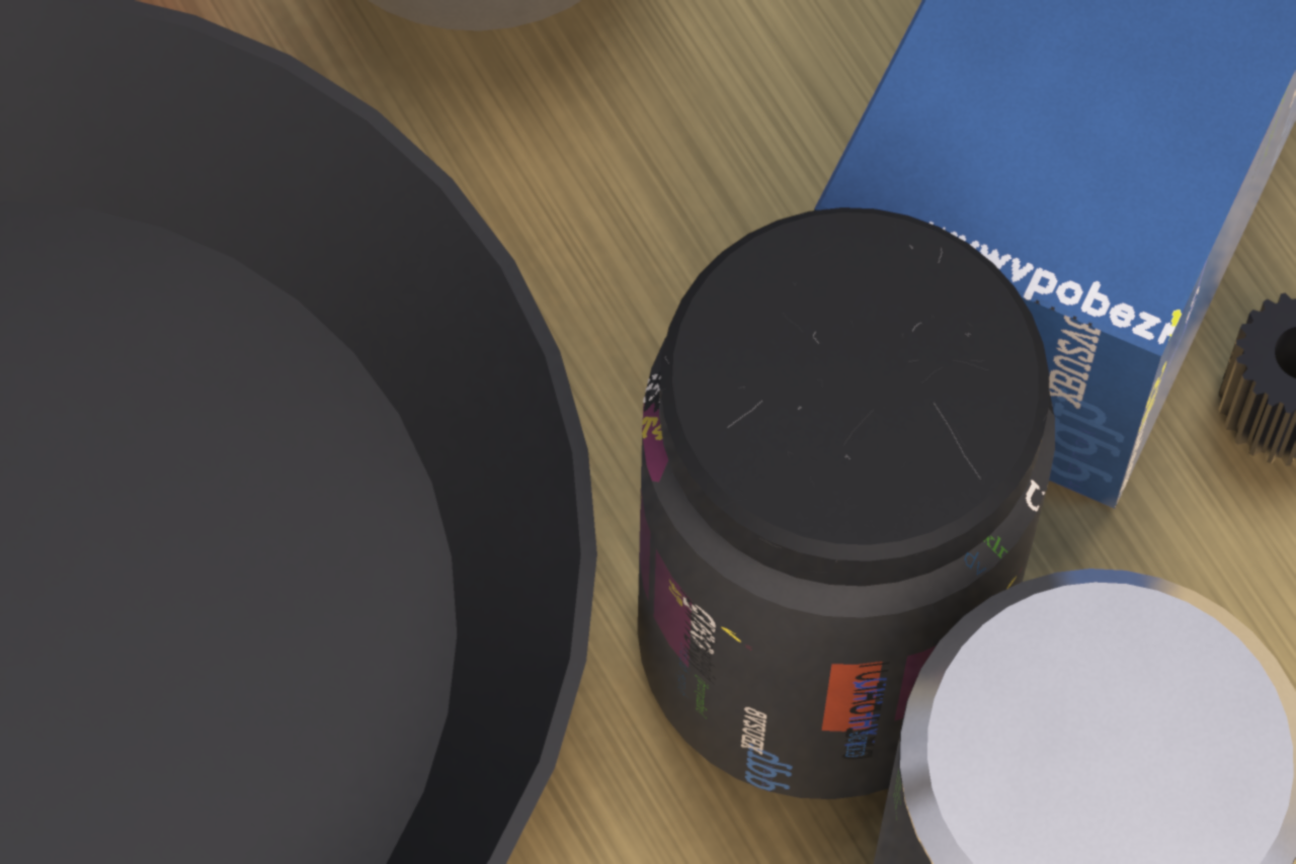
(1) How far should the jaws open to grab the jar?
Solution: 6.8 cm
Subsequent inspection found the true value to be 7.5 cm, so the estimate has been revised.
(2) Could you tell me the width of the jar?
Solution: 7.5 cm
